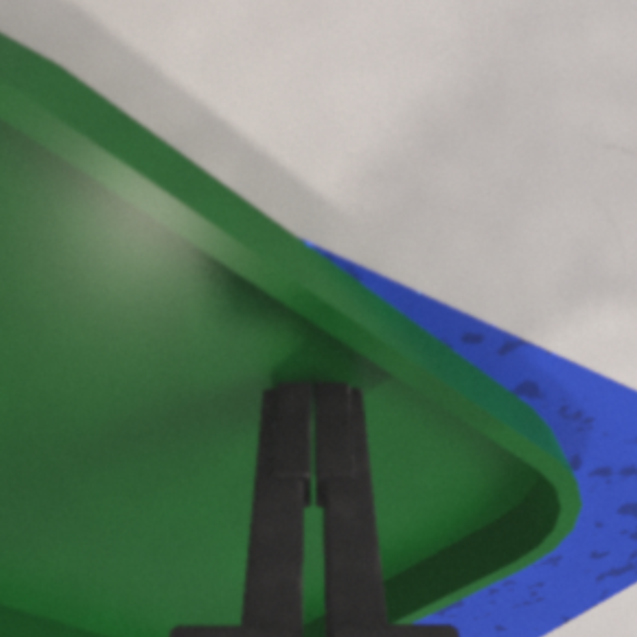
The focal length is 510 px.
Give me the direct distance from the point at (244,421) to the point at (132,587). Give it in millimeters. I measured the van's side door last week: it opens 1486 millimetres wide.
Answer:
104 millimetres
